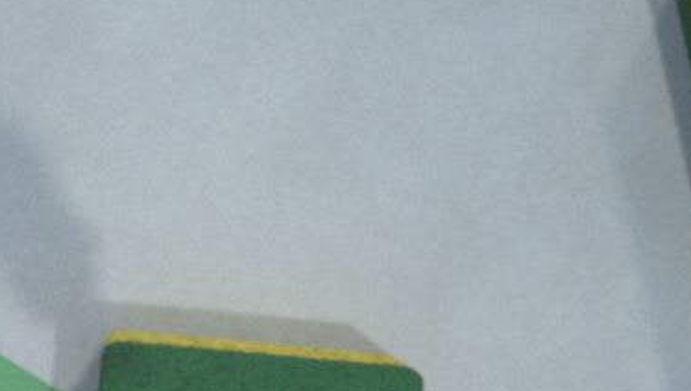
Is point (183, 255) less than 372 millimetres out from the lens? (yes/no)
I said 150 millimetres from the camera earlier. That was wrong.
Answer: Yes.
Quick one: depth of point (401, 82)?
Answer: About 249 millimetres.
